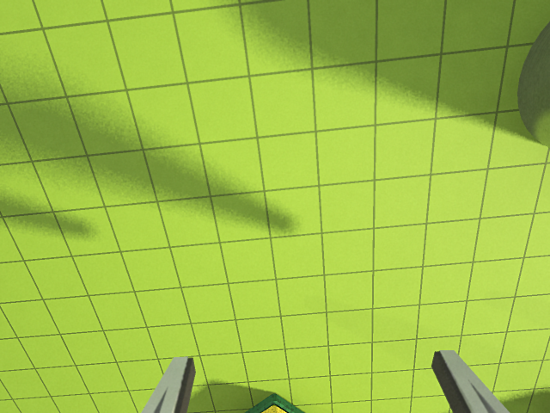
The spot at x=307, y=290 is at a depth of 6.6 inches.
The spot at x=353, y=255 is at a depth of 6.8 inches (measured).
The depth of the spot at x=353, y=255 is 6.8 inches.
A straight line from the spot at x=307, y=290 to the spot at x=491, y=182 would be 3.8 inches long.
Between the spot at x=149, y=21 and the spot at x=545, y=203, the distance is 7.1 inches.
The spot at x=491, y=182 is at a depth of 6.2 inches.
